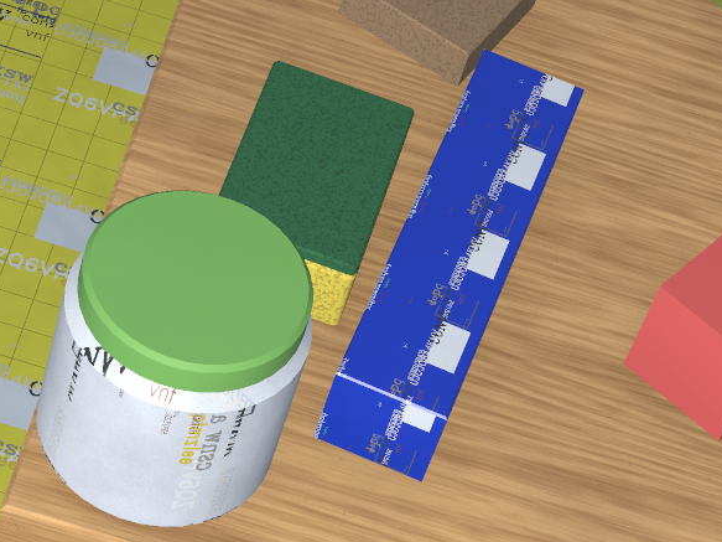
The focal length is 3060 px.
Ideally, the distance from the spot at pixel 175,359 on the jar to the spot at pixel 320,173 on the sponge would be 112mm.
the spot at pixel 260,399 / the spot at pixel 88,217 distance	1372mm.
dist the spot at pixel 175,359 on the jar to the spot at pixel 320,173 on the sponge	169mm.
